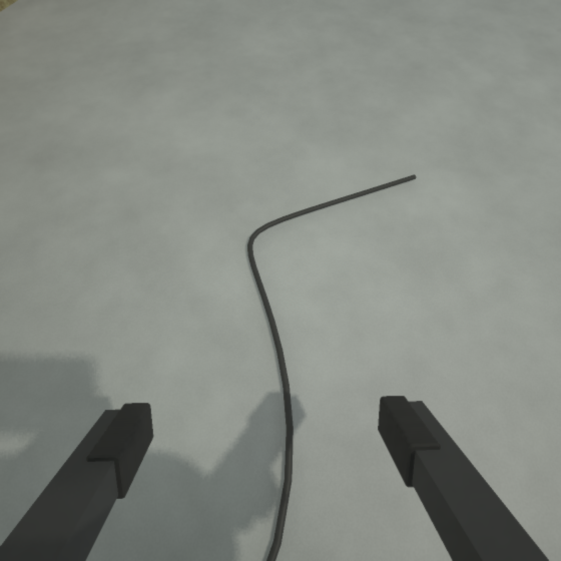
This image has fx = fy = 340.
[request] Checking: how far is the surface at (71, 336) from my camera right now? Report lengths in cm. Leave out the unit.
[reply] 18.3
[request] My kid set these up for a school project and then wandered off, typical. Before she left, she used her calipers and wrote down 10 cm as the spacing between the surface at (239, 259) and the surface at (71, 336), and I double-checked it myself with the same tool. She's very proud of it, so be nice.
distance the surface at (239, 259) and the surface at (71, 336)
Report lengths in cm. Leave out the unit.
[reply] 10
